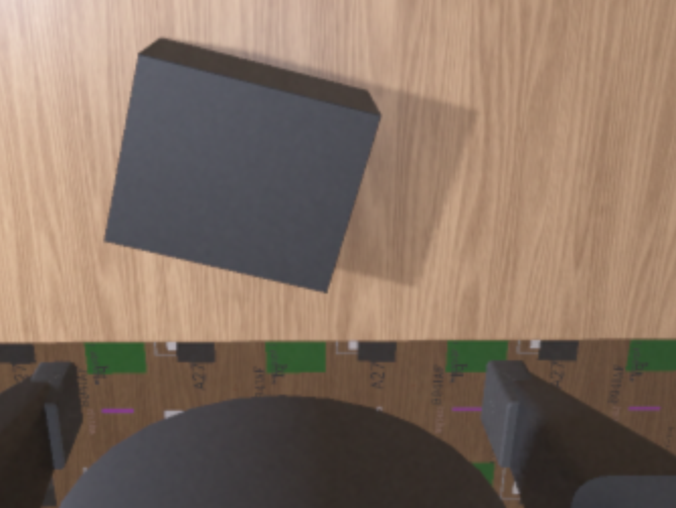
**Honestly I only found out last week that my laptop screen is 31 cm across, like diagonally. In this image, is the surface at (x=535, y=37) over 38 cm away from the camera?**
Yep

